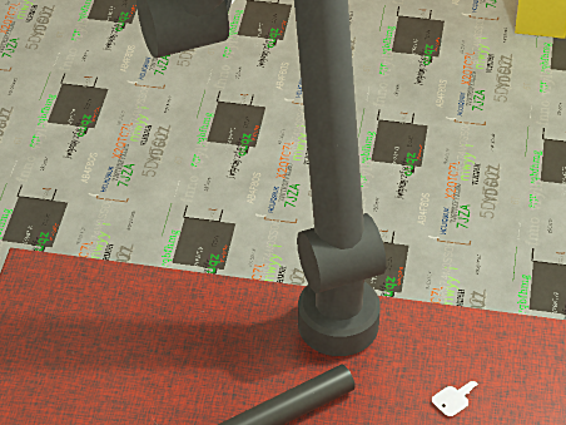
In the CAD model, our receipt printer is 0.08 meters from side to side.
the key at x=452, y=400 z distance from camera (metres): 1.46
